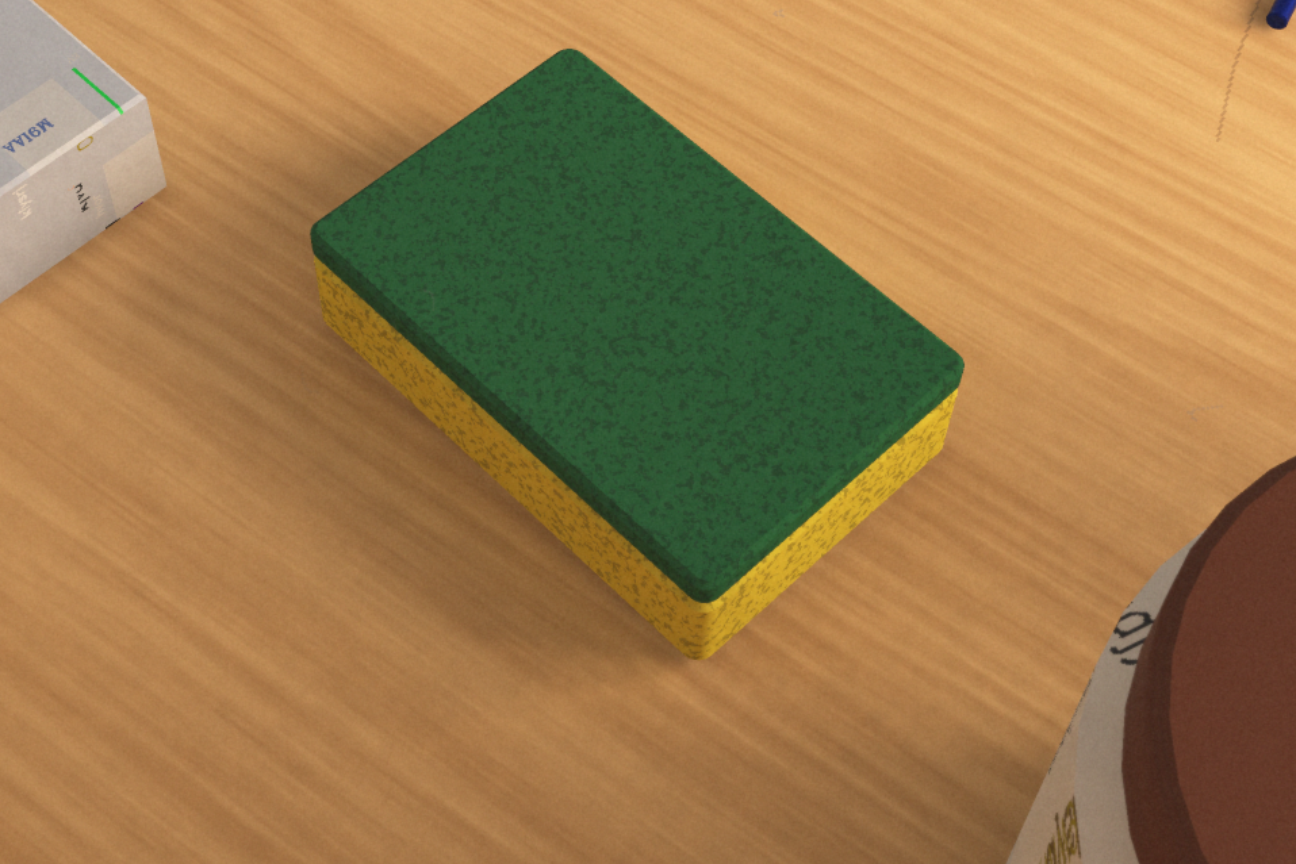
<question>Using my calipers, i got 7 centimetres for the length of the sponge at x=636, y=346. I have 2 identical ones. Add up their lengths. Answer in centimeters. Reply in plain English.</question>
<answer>It works out to 14 centimetres.</answer>
